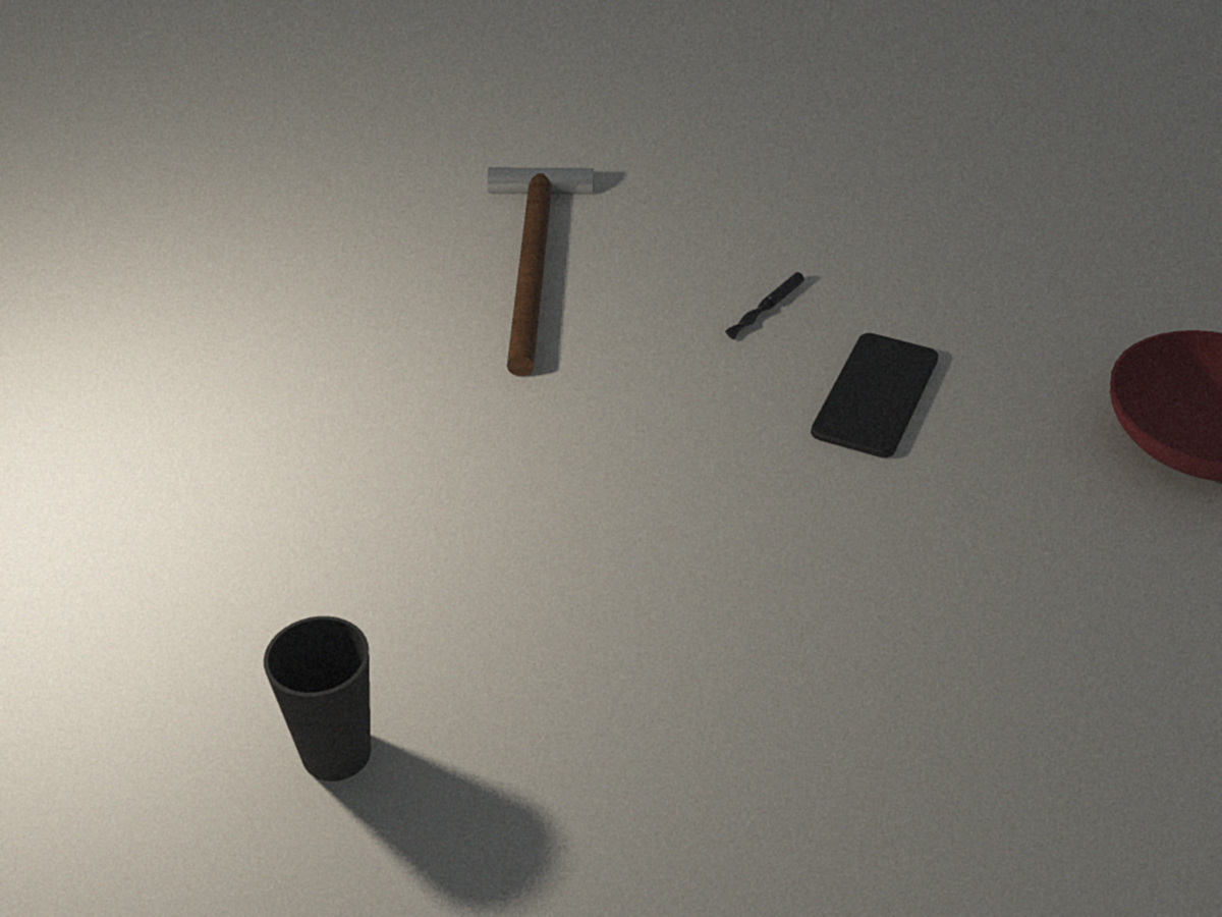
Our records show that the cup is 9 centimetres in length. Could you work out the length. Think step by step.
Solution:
Actual span ≈ 9.0 cm (from the question)
Answer: 9.0 cm
